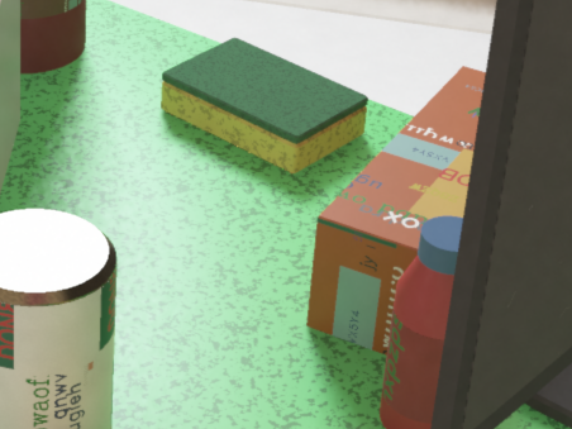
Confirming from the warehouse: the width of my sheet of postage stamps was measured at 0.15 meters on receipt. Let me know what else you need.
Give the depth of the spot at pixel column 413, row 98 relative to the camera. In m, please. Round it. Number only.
2.72
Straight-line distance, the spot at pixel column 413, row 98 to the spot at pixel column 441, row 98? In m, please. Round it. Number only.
1.69
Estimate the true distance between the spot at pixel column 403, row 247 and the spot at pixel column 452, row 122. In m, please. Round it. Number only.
0.13
